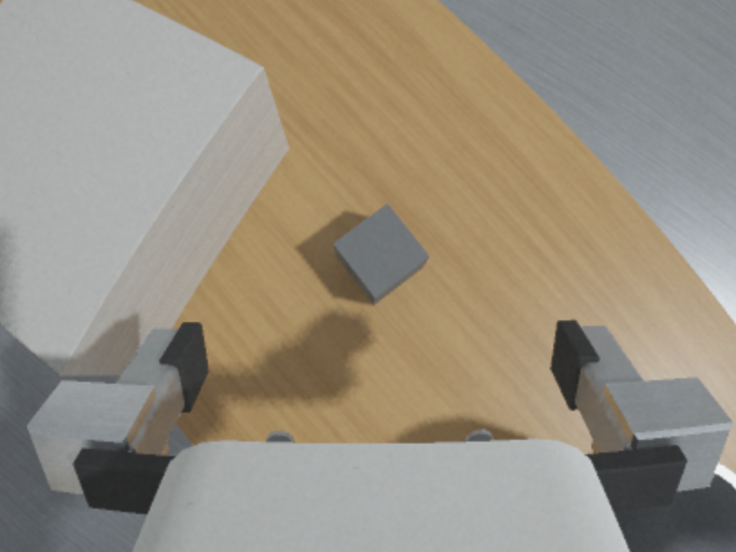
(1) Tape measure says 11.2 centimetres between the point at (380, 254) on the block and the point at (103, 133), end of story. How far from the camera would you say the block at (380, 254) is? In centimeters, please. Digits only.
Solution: 23
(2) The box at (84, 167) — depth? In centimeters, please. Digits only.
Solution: 18.2
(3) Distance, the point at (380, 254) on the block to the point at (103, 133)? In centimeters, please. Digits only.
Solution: 11.2
